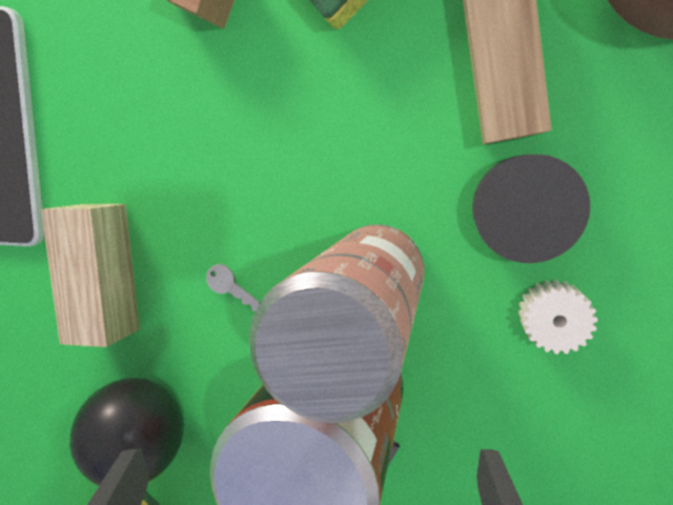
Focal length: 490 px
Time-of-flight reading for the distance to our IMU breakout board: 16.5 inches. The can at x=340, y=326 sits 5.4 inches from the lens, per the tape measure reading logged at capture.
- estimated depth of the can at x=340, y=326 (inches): 5.4
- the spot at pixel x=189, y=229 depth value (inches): 10.8
